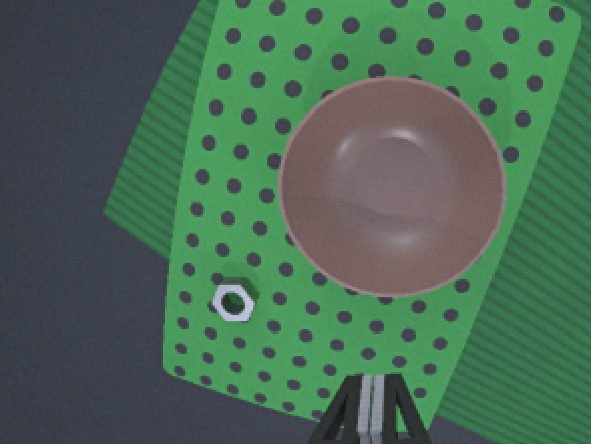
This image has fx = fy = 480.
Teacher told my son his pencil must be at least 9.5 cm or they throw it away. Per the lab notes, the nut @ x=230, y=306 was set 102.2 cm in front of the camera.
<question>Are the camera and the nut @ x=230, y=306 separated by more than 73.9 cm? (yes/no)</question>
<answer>Yes</answer>
